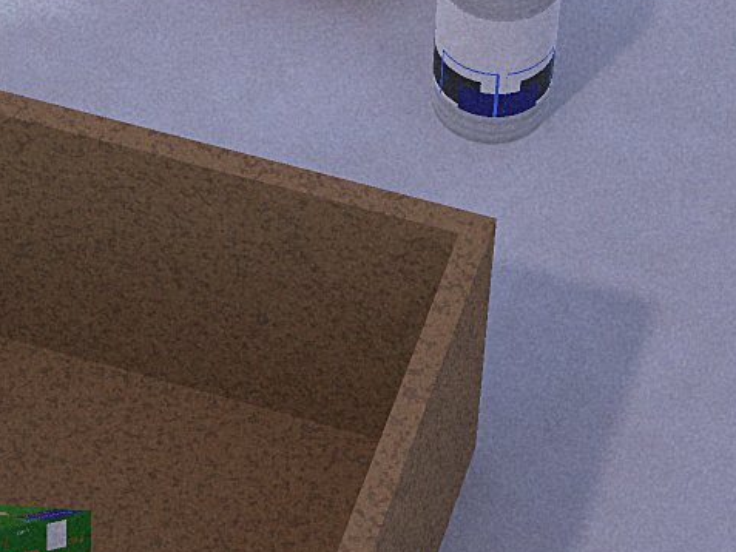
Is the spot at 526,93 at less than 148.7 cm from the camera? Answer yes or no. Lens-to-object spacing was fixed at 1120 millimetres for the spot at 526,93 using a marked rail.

Yes

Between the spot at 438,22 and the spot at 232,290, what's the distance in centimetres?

Approx. 14.9 cm

